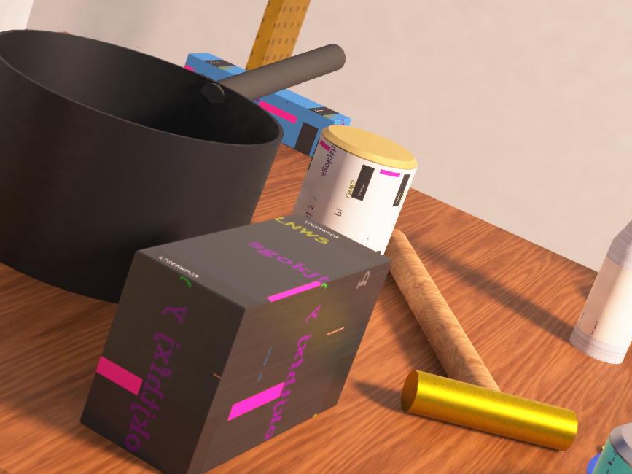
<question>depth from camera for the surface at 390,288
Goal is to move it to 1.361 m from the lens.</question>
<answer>1.118 m or so.</answer>
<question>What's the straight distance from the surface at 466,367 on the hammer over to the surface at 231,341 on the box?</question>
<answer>I'd say 0.289 m.</answer>
